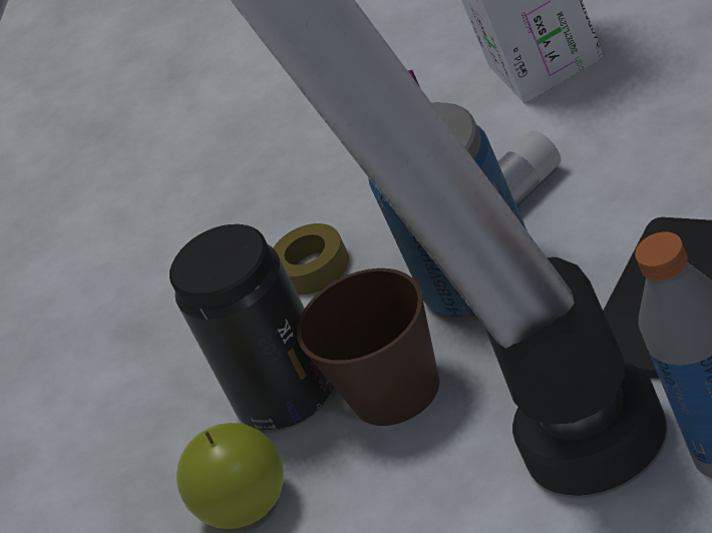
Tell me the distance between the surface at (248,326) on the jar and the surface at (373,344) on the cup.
0.11m
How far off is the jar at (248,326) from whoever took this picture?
2.16m
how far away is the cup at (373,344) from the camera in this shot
2.23m
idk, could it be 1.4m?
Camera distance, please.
2.23m
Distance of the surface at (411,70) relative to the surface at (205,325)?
0.34m
